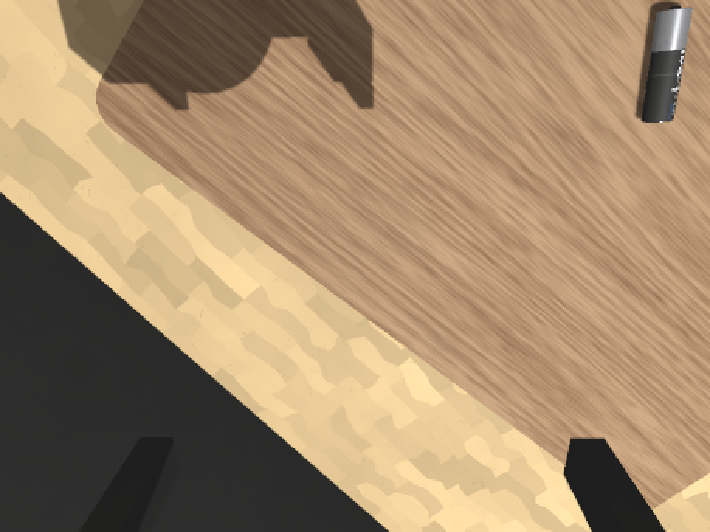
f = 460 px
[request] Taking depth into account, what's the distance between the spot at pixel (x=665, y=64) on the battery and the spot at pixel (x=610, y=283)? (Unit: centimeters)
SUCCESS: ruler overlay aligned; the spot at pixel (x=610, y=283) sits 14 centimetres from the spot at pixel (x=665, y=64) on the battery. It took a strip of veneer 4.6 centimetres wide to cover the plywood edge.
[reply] 14
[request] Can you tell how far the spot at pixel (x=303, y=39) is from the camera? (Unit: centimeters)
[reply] 26.9
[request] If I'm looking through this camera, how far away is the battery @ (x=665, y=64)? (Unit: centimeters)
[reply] 25.2
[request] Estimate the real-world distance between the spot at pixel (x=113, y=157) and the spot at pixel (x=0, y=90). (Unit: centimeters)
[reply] 7.3
